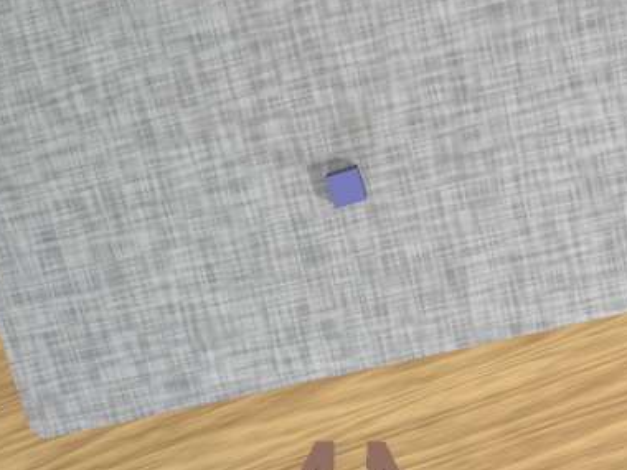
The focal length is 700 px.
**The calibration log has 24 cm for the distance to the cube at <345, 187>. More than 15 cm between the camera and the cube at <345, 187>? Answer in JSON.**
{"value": true}

